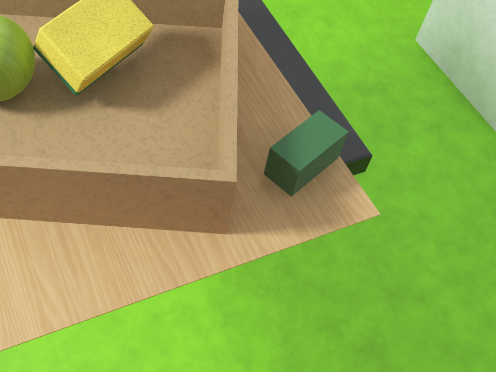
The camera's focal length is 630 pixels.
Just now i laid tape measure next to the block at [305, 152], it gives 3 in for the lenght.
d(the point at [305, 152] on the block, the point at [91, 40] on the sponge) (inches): 8.4
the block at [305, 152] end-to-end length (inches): 3
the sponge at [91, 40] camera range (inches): 22.4
